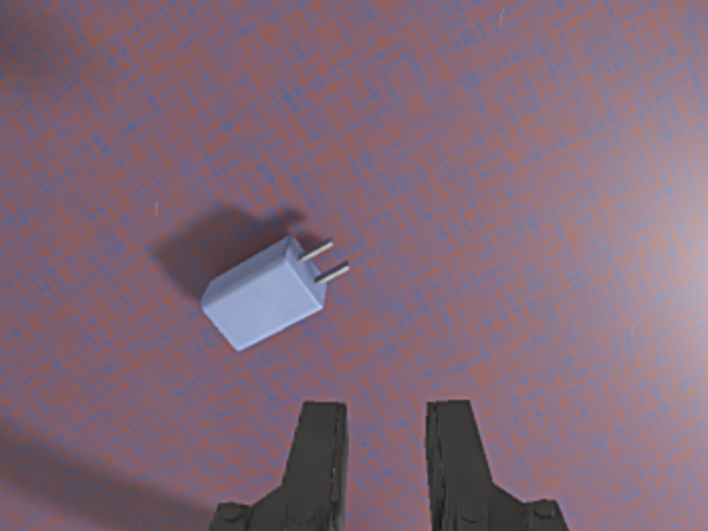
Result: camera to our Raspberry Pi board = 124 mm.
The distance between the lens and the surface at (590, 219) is 239 mm.
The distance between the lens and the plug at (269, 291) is 235 mm.
